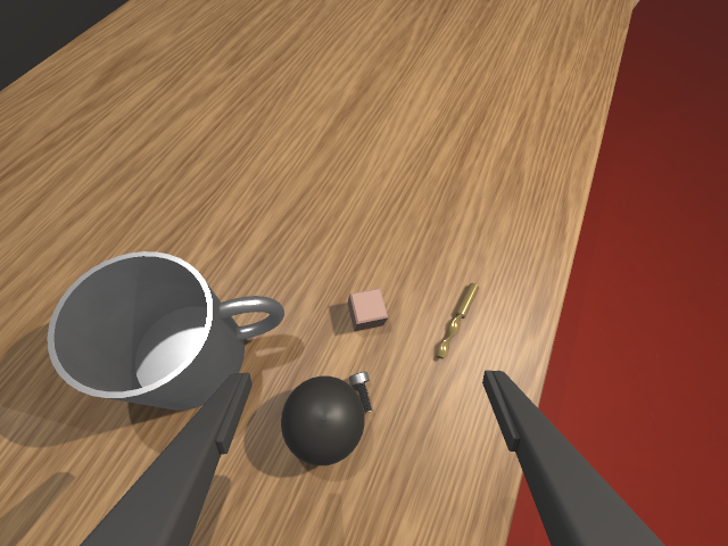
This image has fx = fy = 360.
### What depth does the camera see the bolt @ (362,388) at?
Approximately 0.276 metres.

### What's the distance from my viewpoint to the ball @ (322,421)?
0.22 metres.

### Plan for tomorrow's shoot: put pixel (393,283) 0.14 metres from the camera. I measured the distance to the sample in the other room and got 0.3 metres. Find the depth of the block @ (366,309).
Approximately 0.285 metres.

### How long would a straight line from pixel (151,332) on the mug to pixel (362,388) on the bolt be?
My estimate is 0.169 metres.

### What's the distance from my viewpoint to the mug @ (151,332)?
0.281 metres, roughly.

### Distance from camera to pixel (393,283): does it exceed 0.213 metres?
yes

